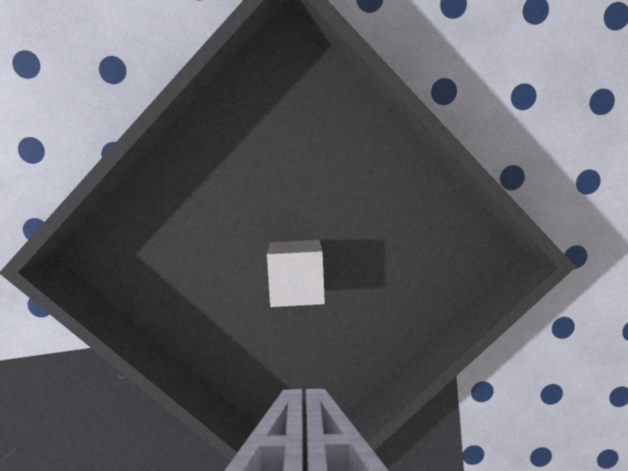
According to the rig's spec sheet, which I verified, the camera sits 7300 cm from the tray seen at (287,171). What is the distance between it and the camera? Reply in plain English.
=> 7300 cm can't be right. It looks like about 25.6 cm.
